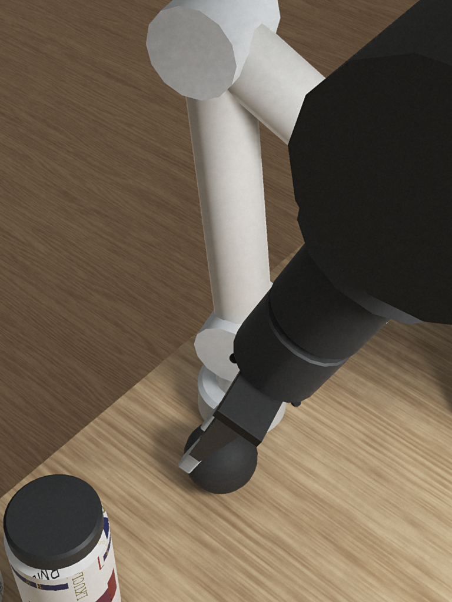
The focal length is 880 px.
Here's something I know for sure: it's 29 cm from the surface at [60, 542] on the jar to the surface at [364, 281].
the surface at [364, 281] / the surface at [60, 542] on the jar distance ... 29 cm.
